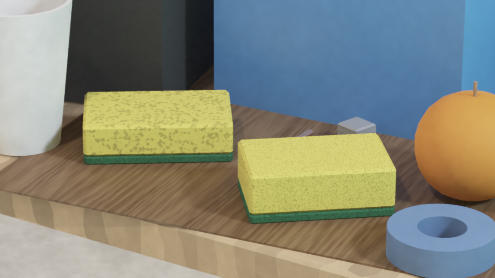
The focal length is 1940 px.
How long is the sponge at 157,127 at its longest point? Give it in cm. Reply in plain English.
I'd put the sponge at 157,127 at 10 cm.
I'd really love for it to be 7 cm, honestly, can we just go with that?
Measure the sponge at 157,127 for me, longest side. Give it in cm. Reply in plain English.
I make the sponge at 157,127 about 10 cm.
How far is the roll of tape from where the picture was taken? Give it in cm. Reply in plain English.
The depth is 121 cm.
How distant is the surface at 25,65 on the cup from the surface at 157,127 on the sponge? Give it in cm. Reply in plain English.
It comes to 10 cm.
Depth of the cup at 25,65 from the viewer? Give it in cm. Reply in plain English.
Estimated at 135 cm.
